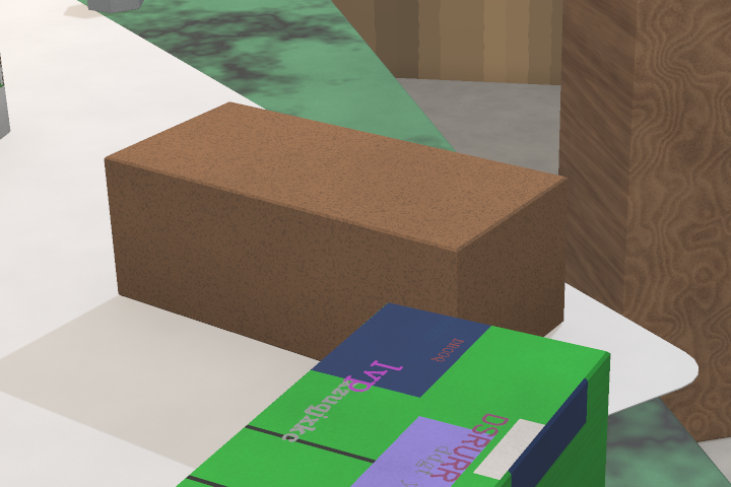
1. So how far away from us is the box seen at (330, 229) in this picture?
Approximately 50.8 centimetres.
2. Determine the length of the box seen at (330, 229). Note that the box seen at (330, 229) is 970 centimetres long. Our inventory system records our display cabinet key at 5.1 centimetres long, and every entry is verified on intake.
I think there's been a mix-up: it looks like 17.1 centimetres, not 970 centimetres.
